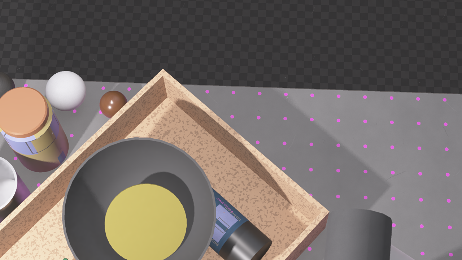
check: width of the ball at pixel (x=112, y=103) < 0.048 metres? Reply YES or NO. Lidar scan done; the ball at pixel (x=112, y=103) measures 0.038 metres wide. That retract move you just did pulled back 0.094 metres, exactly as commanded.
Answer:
YES.
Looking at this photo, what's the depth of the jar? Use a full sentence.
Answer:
The jar is at a depth of 1.194 metres.
